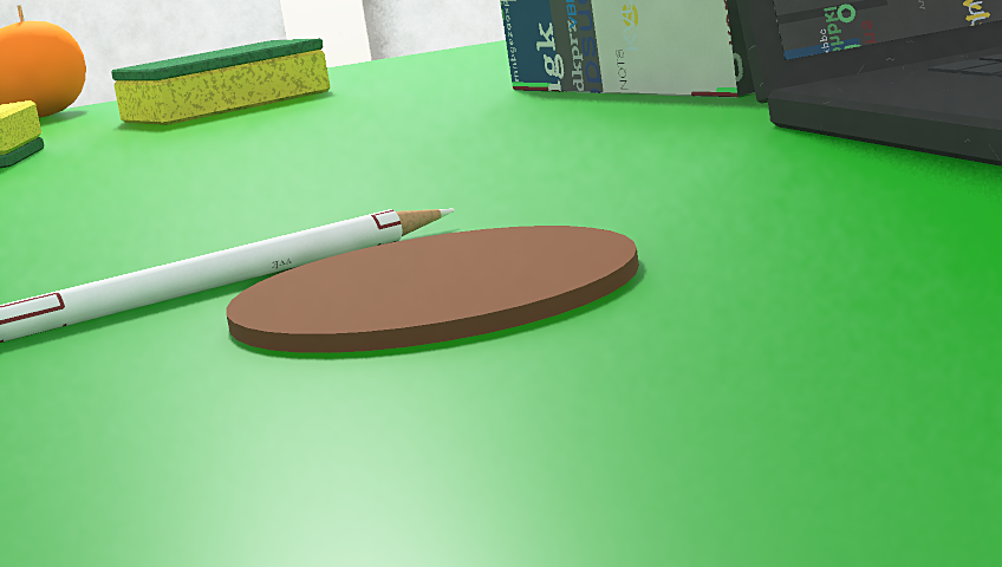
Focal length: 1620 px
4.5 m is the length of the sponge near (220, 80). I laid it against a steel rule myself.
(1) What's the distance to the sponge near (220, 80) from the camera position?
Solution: approximately 33.6 inches
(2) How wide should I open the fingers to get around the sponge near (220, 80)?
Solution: approximately 1.3 inches
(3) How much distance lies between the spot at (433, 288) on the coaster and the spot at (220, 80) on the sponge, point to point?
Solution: approximately 20.8 inches
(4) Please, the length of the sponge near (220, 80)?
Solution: That 4.5 m doesn't fit this picture. I'd estimate 4.5 inches.
